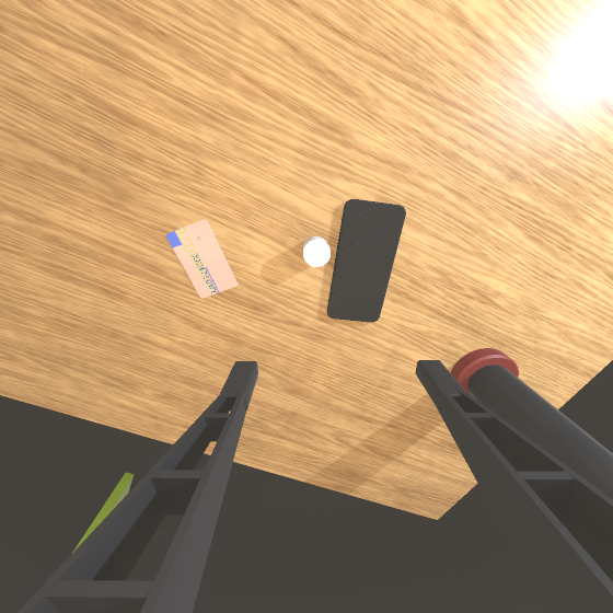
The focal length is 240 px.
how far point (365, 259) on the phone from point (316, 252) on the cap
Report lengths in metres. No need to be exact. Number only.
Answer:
0.06
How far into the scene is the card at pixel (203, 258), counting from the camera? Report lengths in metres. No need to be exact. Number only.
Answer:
0.3
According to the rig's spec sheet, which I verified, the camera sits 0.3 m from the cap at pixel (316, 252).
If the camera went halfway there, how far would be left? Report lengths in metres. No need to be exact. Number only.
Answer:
0.15
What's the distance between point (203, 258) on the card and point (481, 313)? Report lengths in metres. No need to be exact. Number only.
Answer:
0.41
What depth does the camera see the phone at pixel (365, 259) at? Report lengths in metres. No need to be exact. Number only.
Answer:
0.33
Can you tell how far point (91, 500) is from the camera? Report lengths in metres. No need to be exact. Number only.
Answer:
1.8
